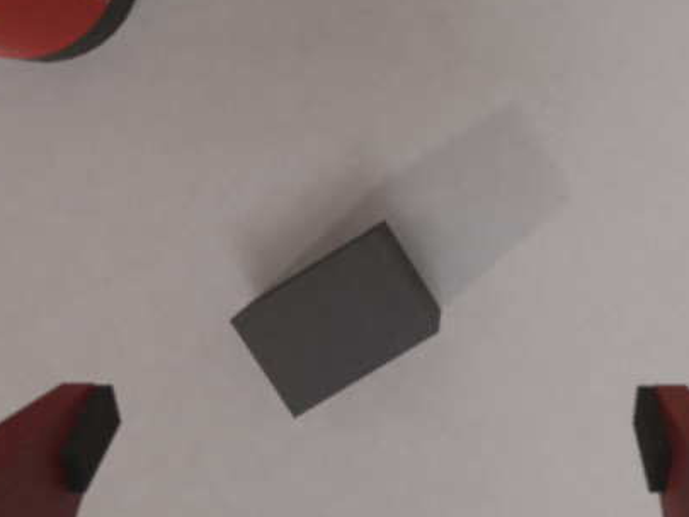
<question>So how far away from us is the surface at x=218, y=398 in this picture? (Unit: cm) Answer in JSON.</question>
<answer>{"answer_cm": 25.4}</answer>
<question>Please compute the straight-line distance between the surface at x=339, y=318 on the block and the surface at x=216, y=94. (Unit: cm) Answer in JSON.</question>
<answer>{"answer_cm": 6.7}</answer>
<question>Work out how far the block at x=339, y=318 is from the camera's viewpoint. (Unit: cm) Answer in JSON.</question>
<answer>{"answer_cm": 21.9}</answer>
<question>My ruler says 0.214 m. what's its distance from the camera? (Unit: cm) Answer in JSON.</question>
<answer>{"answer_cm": 21.4}</answer>
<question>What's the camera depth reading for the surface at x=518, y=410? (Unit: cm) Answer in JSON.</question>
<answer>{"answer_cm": 23.8}</answer>
